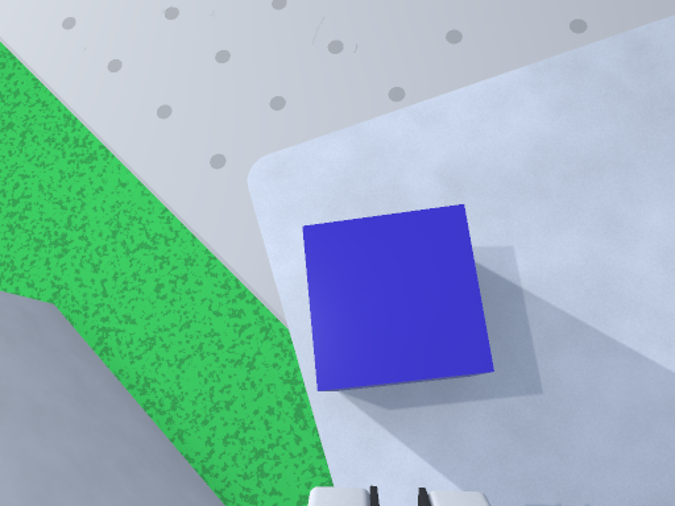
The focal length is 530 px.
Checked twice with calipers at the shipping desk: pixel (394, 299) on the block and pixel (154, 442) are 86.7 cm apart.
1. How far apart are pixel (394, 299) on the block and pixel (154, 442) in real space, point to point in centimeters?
86.7 cm.
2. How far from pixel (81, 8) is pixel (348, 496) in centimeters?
30.6 cm.
